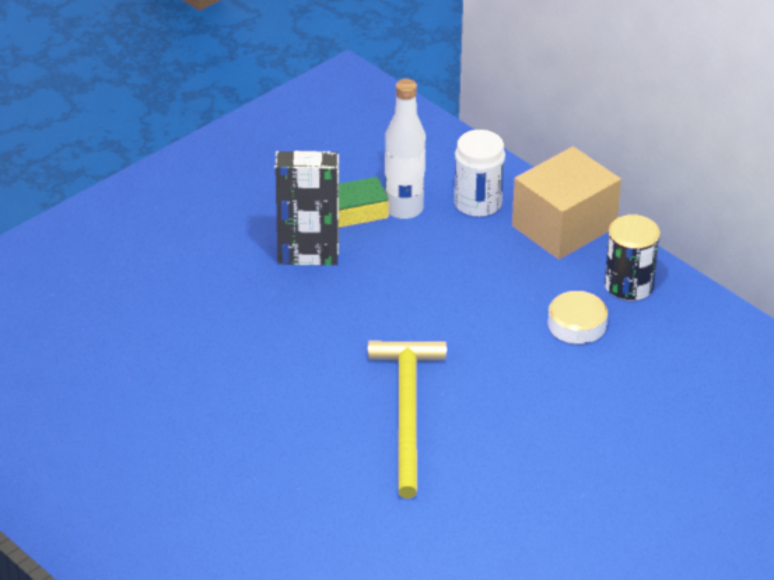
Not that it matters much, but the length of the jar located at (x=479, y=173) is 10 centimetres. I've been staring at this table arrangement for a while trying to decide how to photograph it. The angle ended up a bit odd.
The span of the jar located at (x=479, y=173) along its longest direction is 10 centimetres.
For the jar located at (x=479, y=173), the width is 5 centimetres.
